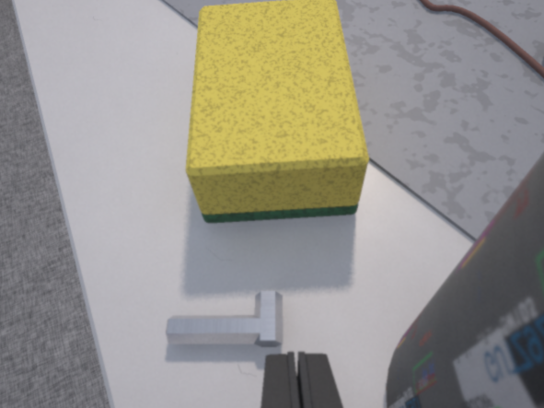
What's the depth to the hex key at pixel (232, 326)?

I'd estimate 13.9 centimeters.

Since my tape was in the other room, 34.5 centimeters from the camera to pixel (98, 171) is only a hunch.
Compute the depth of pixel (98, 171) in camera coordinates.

That's 18.8 centimeters.

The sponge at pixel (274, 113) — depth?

That's 15.1 centimeters.

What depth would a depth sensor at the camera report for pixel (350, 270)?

Approximately 15.7 centimeters.

